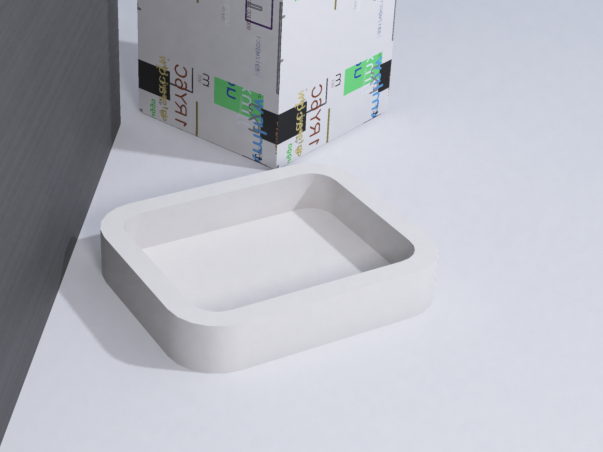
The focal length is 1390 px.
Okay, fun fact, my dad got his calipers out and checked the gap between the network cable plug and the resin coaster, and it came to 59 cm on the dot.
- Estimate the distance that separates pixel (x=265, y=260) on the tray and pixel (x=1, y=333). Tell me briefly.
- roughly 11.1 cm
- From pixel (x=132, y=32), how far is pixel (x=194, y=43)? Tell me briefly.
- Approximately 11.1 cm.
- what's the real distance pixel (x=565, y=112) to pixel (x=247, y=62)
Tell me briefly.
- Roughly 14.3 cm in a straight line.
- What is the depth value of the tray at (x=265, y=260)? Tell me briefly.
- Around 44.9 cm.
